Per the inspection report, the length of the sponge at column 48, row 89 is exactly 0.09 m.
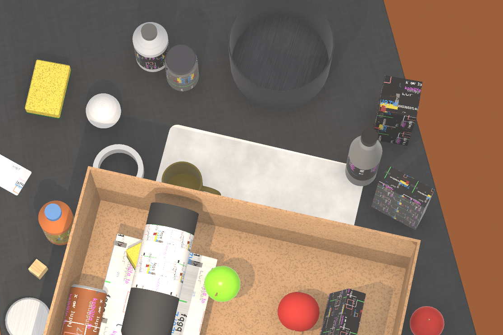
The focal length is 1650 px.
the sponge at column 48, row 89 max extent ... 0.09 m
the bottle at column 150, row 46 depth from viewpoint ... 2.57 m
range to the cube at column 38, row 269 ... 2.54 m
